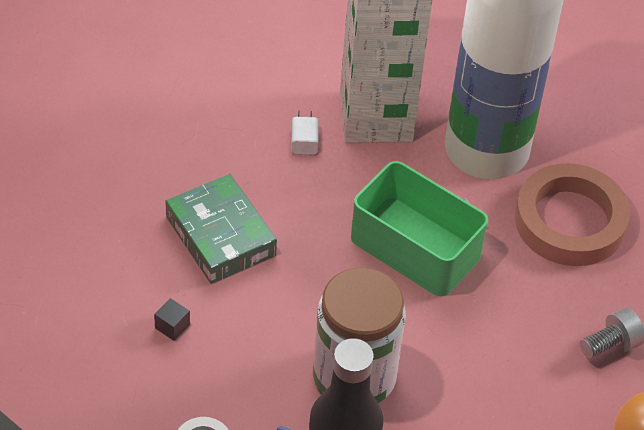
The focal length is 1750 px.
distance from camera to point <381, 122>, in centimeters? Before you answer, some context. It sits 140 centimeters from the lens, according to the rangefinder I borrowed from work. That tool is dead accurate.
140 cm.
